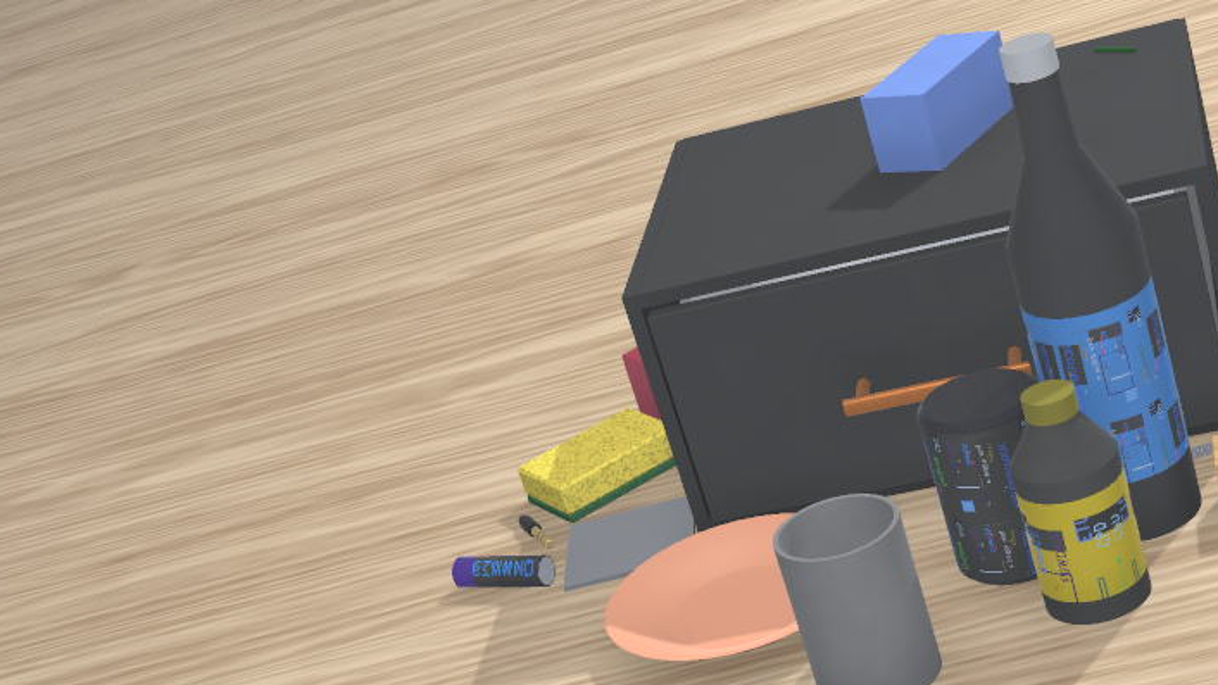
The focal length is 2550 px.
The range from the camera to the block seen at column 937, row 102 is 1.63 m.
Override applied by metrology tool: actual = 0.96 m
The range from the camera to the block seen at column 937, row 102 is 0.96 m.
